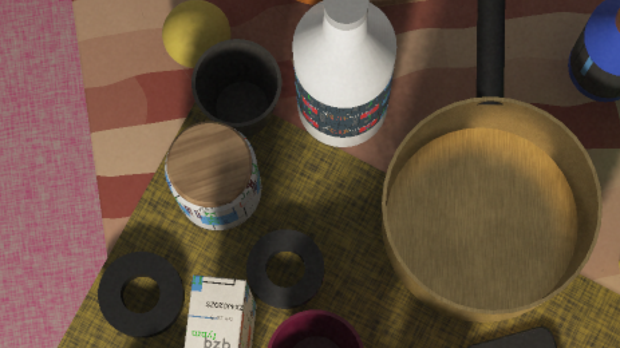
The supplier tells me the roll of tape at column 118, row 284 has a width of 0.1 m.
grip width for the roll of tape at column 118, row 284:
0.1 m
